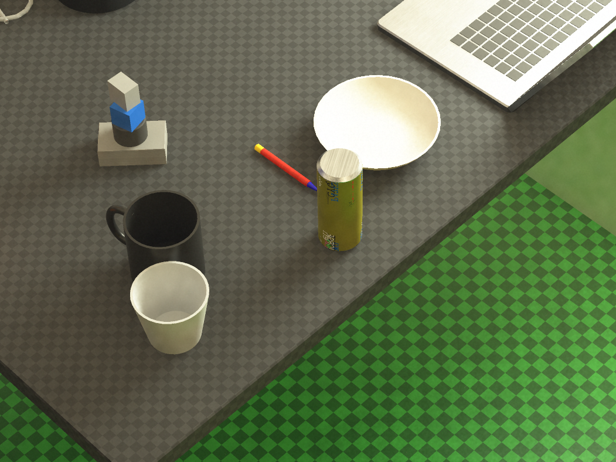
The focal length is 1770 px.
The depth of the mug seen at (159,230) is 6.9 ft.
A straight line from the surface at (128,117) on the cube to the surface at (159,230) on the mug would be 0.5 ft long.
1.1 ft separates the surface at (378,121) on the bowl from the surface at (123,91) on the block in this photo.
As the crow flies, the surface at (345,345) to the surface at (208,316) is 3 ft.
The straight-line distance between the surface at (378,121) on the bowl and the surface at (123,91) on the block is 1.1 ft.
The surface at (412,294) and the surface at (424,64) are 2.5 ft apart.
